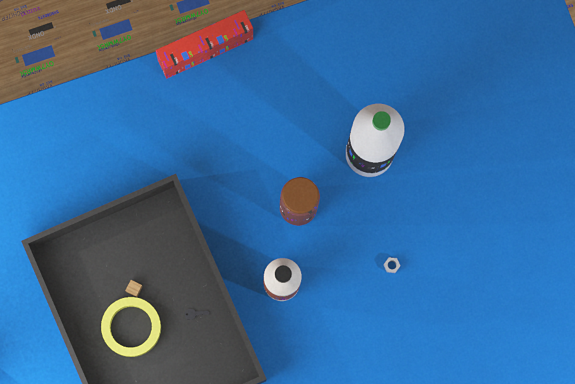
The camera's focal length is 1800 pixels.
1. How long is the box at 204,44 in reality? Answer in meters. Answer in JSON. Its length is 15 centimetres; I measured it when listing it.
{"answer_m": 0.15}
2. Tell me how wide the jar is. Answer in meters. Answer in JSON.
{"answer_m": 0.06}
